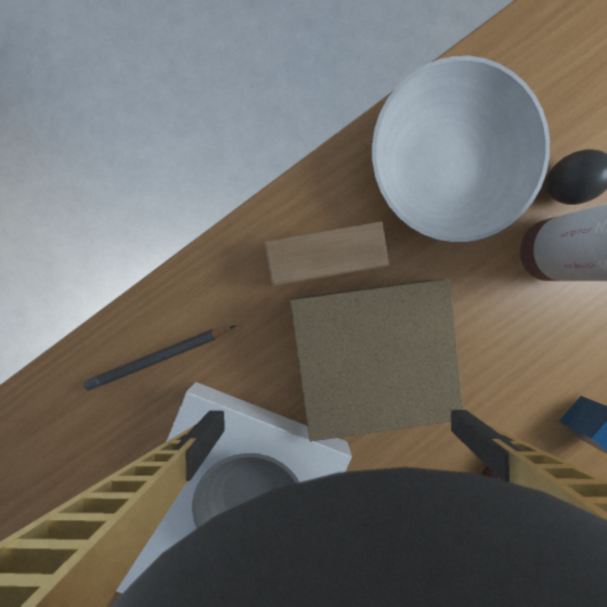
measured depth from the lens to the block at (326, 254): 0.227 m.
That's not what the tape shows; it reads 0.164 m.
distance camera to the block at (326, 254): 0.164 m.
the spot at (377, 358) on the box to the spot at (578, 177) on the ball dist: 0.143 m.
